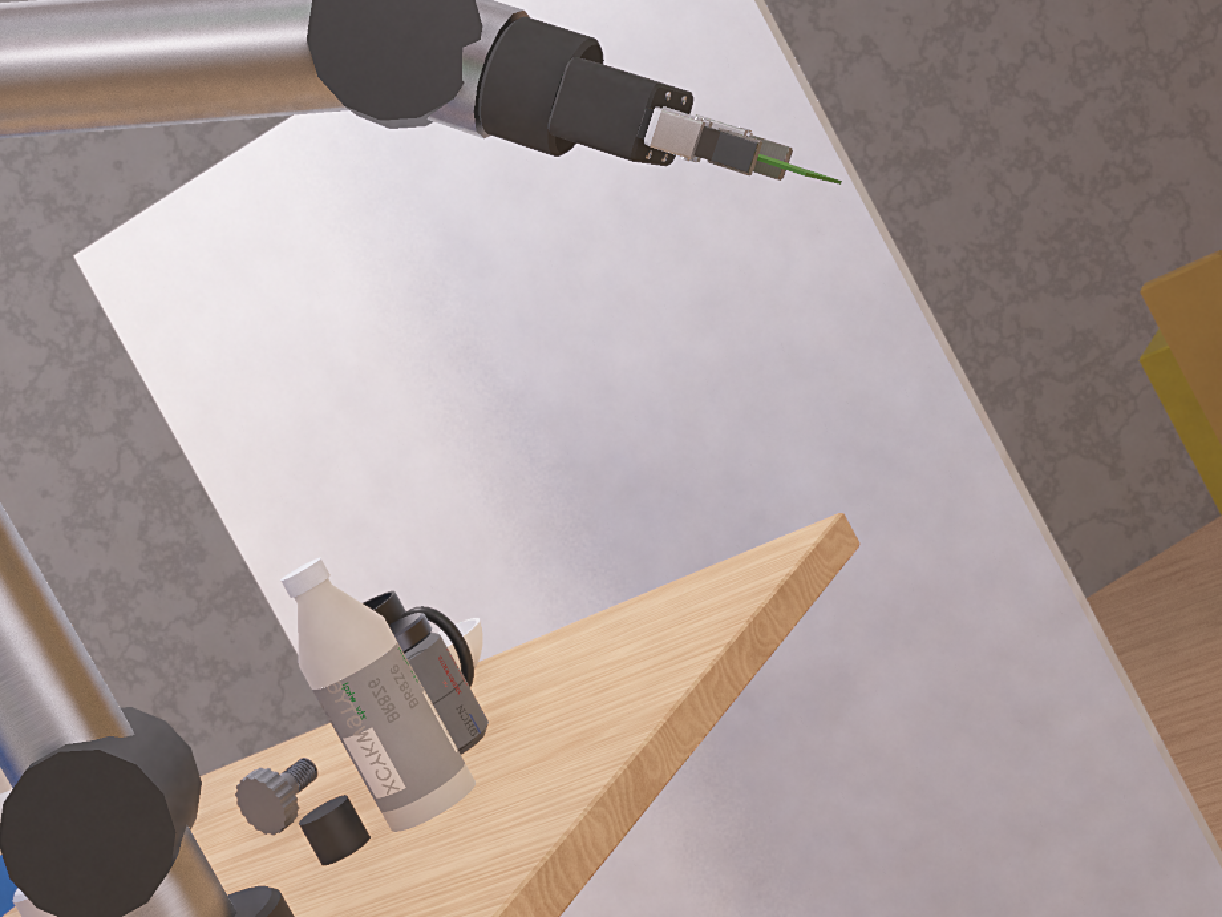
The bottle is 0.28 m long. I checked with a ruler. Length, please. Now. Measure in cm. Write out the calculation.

Real size = 28.0 cm (your figure)
So the length is 28.0 cm.
